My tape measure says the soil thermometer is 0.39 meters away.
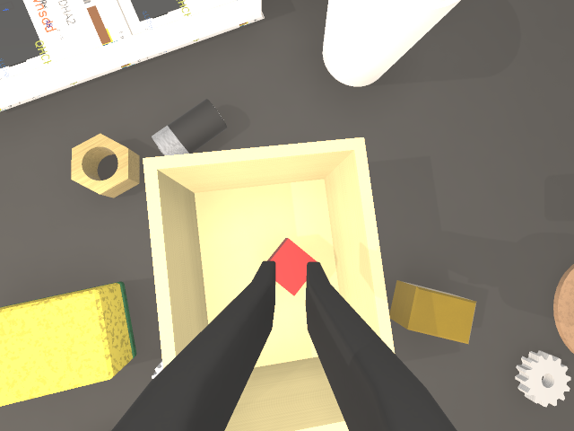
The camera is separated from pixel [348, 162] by 0.18 meters.
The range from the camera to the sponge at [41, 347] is 0.19 meters.
